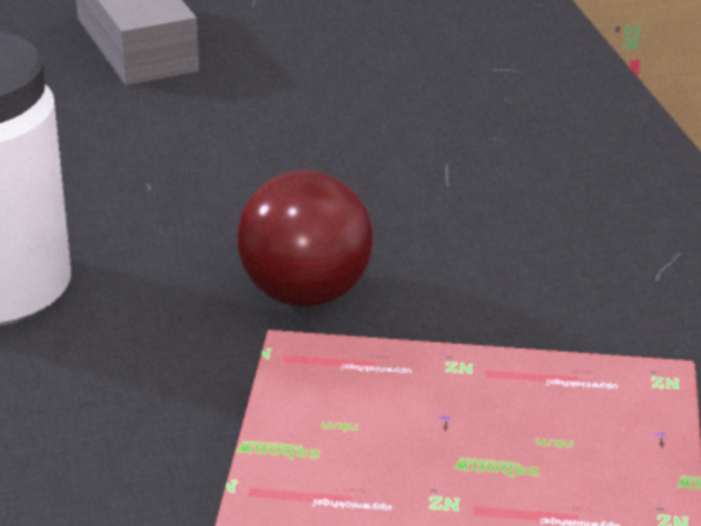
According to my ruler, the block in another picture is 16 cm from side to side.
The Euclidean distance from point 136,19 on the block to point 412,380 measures 32 cm.
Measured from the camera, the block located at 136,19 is 90 cm away.
